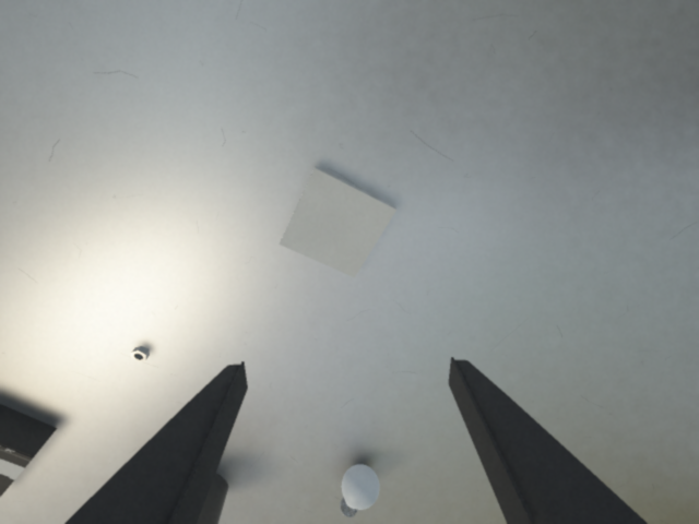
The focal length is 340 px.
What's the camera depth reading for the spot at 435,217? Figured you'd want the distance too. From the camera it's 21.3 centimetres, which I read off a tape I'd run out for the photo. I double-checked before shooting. The depth of the spot at 435,217 is 21.3 centimetres.
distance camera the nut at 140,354 The distance between the lens and the nut at 140,354 is 26.9 centimetres.
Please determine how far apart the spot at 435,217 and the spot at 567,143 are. Between the spot at 435,217 and the spot at 567,143, the distance is 8.2 centimetres.
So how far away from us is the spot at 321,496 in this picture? The spot at 321,496 has a depth from the camera of 37.3 centimetres.
